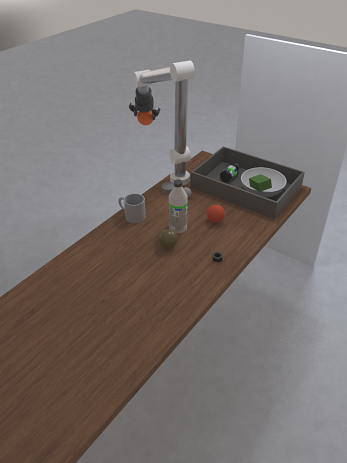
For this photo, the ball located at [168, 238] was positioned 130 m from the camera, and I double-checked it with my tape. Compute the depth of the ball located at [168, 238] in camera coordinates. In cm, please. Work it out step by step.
130 m can't be right, so I'll go by the picture.
Physical size ≈ 6.3 cm
Edges: (158, 238), (177, 238)
Size in pixels = 177 − 158 = 19 px
Focal length ≈ 440 px
Depth = focal length × physical size ÷ size in pixels = 440 × 6.3 ÷ 19 = 145.9 cm
